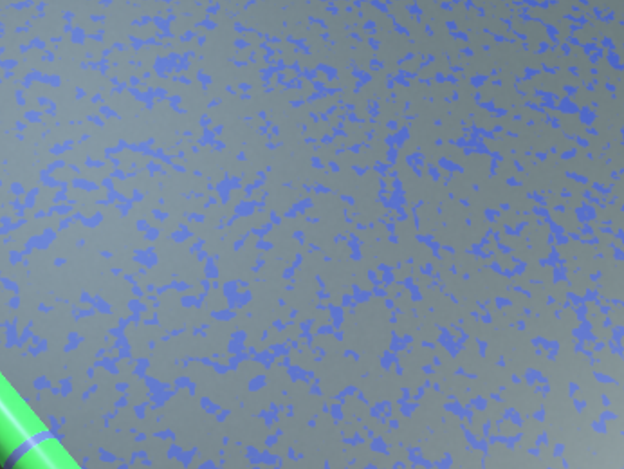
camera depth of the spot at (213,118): 20.3 cm
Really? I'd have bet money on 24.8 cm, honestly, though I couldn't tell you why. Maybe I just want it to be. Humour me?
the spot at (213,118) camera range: 20.3 cm
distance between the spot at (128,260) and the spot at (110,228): 0.7 cm
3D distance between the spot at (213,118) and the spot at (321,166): 2.3 cm
